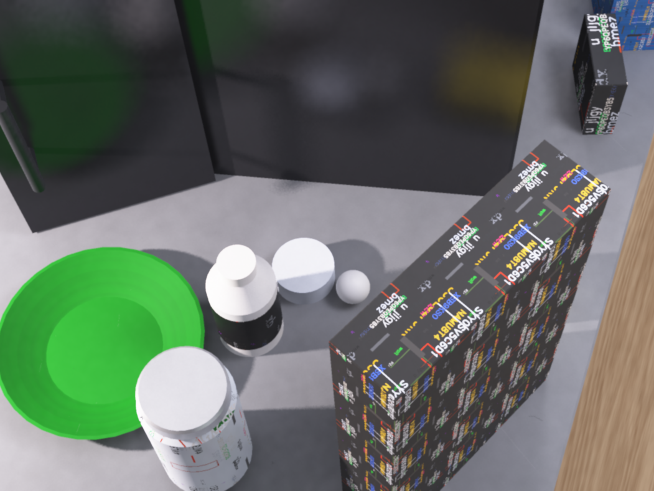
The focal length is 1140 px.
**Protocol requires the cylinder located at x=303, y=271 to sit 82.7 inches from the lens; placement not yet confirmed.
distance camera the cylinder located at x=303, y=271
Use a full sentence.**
The cylinder located at x=303, y=271 sits 38.5 inches from the camera.

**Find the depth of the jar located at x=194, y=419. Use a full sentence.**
Measured from the camera, the jar located at x=194, y=419 is 31.2 inches away.

